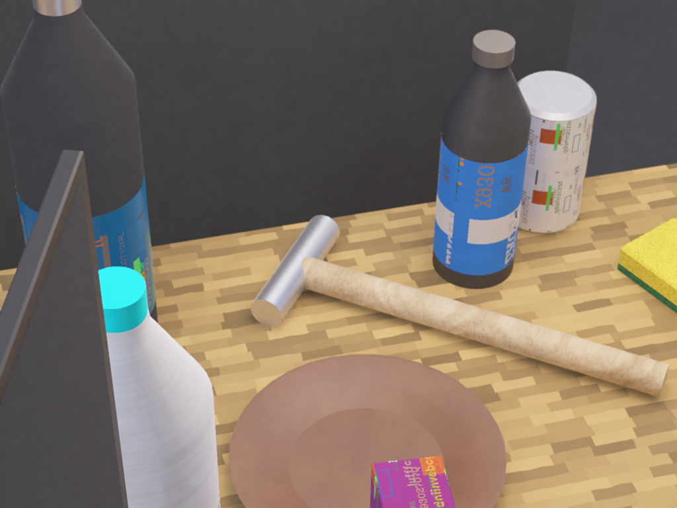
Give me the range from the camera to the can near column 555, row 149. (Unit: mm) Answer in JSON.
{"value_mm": 1162}
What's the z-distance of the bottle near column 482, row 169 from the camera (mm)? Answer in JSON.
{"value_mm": 1093}
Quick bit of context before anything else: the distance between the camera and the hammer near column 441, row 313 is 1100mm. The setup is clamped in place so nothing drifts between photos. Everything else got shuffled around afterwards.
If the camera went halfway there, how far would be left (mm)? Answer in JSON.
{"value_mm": 550}
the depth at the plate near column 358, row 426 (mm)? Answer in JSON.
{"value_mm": 1038}
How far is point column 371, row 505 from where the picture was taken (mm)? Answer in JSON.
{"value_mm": 804}
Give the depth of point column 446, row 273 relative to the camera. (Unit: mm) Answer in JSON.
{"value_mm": 1154}
